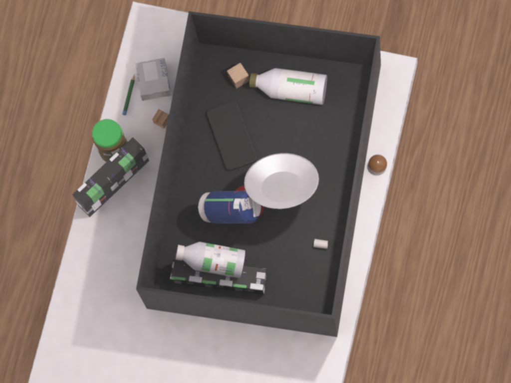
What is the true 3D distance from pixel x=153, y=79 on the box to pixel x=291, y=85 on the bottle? 1 foot
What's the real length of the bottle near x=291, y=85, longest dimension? 0.5 feet
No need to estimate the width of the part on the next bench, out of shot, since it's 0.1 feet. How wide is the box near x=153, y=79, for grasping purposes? 0.2 feet
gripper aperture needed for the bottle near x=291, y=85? 0.2 feet
